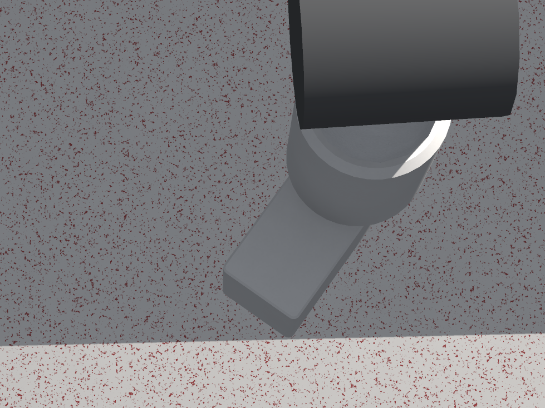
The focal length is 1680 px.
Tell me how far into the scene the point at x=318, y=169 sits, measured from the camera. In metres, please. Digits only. 0.549
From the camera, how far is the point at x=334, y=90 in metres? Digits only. 0.449
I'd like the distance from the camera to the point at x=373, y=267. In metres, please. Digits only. 1.601
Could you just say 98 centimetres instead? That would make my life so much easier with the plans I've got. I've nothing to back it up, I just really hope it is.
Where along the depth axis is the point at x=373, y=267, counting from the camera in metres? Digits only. 1.601
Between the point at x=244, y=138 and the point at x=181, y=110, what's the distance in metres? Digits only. 0.066
